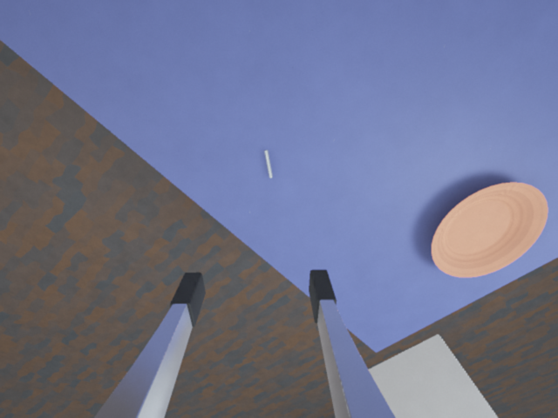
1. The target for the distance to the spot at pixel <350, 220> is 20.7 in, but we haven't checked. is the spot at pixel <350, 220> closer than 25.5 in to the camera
Yes
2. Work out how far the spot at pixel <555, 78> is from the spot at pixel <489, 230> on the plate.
9.5 in
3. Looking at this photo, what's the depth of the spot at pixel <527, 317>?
60.3 in
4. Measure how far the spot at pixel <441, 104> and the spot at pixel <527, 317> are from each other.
79.4 in
